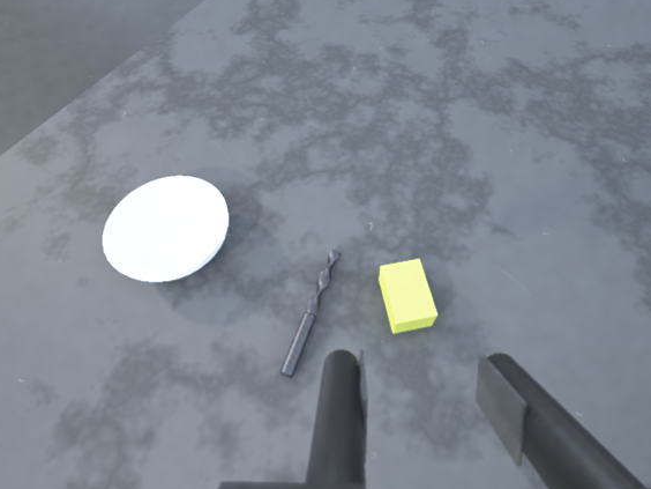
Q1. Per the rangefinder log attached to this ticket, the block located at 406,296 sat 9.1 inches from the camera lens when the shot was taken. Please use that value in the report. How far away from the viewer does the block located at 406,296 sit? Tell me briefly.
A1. It's 9.1 inches away.

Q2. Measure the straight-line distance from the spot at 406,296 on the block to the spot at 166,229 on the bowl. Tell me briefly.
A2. I get 7.3 inches.

